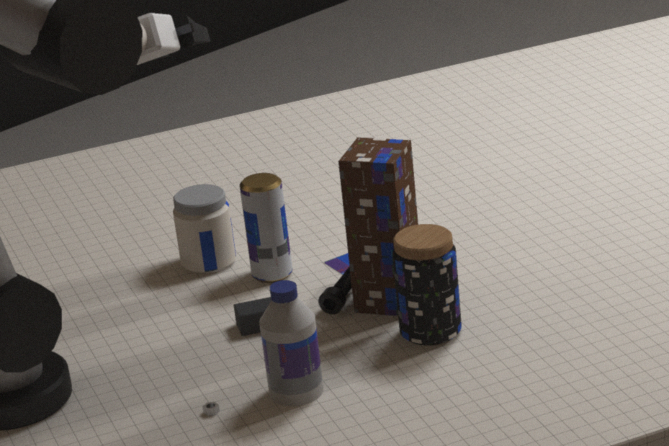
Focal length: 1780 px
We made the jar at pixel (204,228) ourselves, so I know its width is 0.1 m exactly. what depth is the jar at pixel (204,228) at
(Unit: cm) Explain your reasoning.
Real span: about 10.0 cm (your figure)
Opposite edges: (176, 233), (231, 224)
Span in pixels = sqrt((231 - 176)^2 + (233 - 224)^2) = 56 px
Depth = focal length * real span / span in pixels = 1780 * 10.0 / 56 = 317.9 cm
